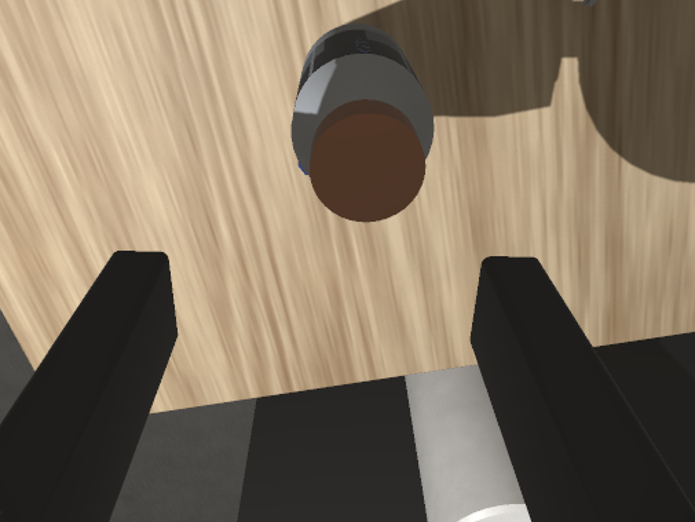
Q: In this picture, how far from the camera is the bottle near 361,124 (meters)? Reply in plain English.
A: About 0.15 m from the camera.
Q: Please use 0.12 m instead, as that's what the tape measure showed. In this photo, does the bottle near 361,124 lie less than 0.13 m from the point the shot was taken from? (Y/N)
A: Y.
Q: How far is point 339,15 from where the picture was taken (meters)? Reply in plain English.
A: That's 0.18 m.
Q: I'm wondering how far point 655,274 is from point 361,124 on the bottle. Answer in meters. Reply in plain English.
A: It comes to 0.16 m.
